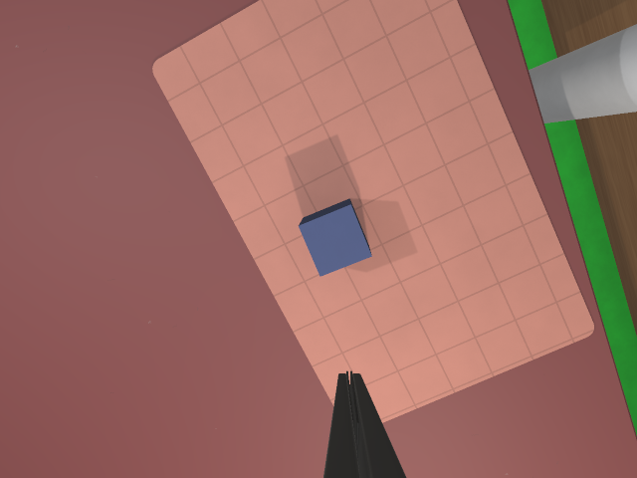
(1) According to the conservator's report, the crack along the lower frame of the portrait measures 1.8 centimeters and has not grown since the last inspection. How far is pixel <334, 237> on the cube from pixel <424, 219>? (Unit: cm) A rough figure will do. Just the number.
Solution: 8
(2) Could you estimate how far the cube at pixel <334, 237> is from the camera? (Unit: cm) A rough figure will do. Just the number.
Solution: 33
